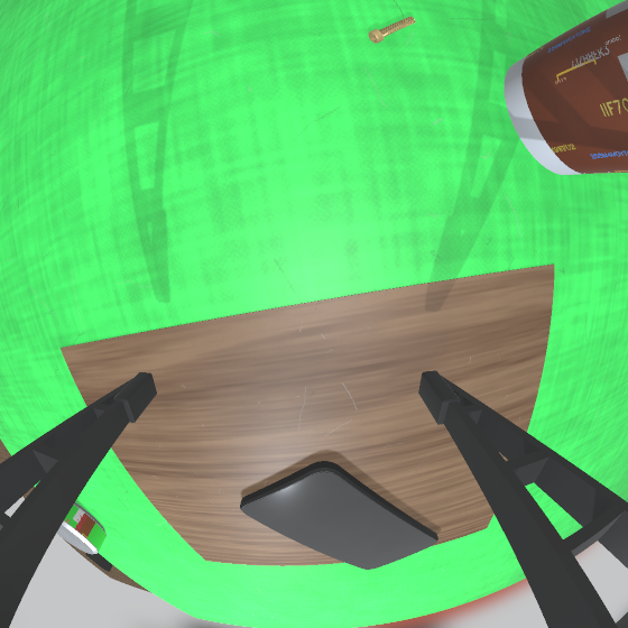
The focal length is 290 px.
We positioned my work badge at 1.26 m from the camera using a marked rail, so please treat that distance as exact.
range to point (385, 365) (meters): 0.13
